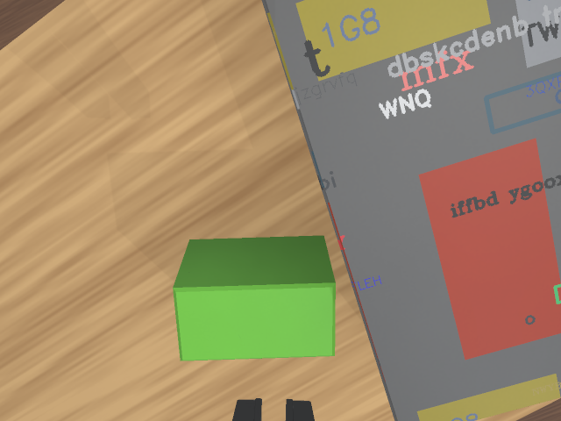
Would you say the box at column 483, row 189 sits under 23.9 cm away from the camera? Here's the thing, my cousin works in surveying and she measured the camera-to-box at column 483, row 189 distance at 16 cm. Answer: yes
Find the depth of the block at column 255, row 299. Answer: 20.2 cm
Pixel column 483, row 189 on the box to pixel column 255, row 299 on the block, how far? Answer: 8.8 cm
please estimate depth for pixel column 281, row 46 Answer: 14.6 cm
